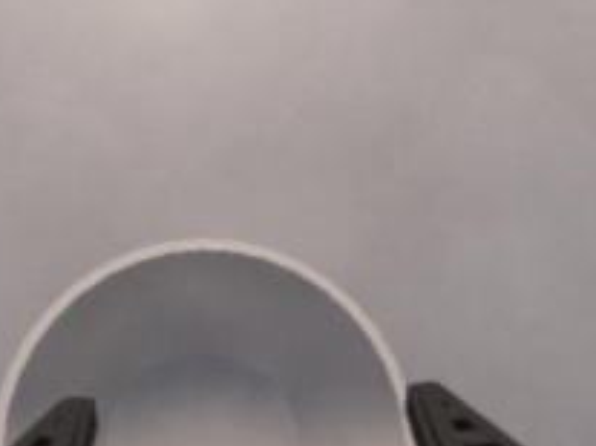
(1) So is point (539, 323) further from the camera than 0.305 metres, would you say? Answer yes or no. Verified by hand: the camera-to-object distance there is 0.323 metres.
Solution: Yes
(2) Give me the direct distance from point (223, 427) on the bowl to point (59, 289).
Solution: 0.08 metres
